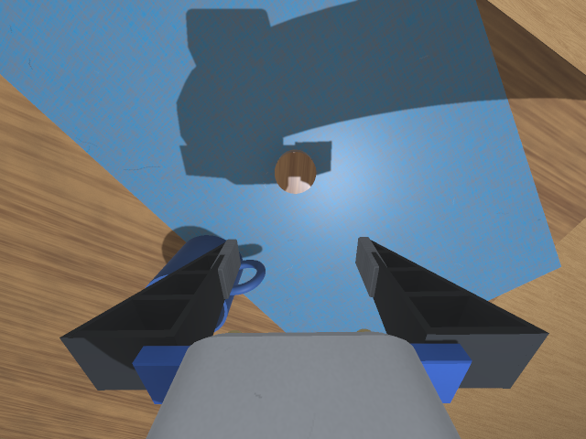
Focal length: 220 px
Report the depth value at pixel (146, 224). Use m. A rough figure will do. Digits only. 0.26
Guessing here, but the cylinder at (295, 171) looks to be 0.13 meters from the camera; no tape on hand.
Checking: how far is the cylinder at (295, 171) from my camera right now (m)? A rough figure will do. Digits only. 0.21
